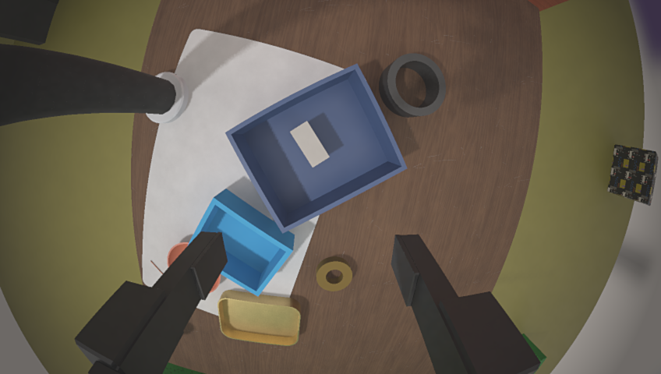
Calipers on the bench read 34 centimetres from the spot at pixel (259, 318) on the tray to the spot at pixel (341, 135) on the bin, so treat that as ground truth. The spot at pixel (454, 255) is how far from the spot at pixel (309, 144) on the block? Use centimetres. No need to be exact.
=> Straight line: 32 centimetres.
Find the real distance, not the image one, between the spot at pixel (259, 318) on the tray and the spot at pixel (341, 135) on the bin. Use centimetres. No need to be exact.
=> Straight line: 34 centimetres.
